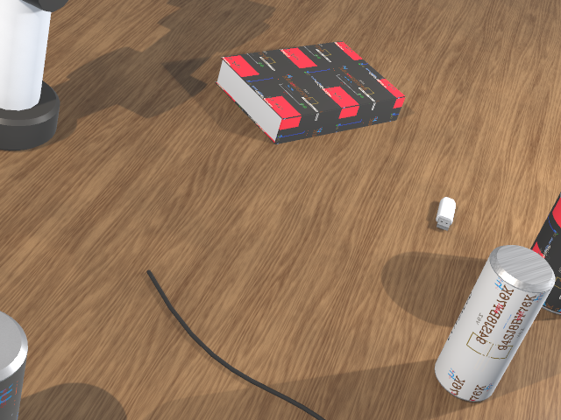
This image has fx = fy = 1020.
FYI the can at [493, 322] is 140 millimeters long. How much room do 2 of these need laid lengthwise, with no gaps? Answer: It works out to 280 millimeters.
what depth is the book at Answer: The camera is 1116 millimeters from the book.
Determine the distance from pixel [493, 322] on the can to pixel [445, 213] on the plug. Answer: Straight line: 261 millimeters.
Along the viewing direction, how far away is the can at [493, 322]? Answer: That's 794 millimeters.
